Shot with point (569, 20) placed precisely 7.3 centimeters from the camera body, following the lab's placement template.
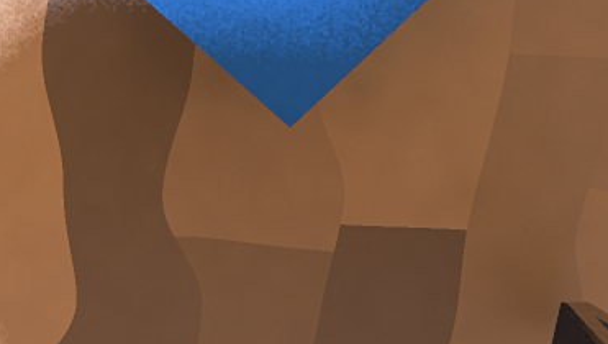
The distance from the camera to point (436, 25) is 7.2 centimeters.
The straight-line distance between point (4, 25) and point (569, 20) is 4.3 centimeters.
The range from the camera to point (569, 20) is 7.3 centimeters.
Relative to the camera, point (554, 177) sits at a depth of 7.9 centimeters.
